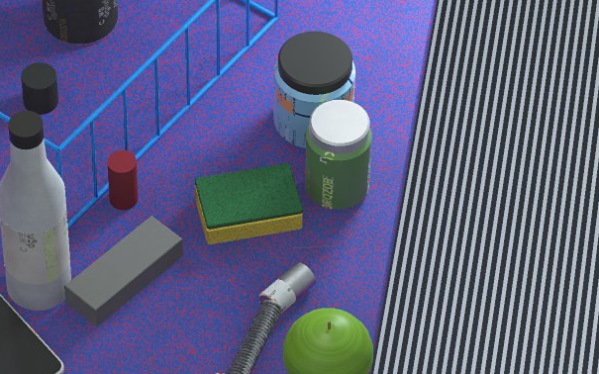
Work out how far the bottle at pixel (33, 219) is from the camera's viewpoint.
About 2.63 m.
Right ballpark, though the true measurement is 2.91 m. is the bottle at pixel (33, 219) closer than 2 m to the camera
No.
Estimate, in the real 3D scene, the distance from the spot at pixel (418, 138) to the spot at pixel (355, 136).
About 1.24 m.
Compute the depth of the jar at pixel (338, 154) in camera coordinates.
About 3.04 m.
